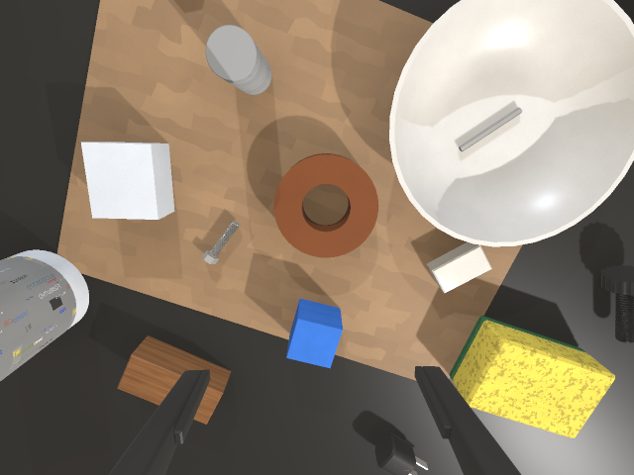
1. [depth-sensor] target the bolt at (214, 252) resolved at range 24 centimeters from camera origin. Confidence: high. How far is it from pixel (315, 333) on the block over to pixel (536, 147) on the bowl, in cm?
A string stretched from pixel (315, 333) on the block to pixel (536, 147) on the bowl would measure 18.4 centimeters.
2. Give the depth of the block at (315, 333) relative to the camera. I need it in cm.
Relative to the camera, the block at (315, 333) sits at a depth of 23 centimeters.
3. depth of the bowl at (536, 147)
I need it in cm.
The bowl at (536, 147) sits 22.3 centimeters from the camera.
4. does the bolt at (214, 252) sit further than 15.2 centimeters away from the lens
yes
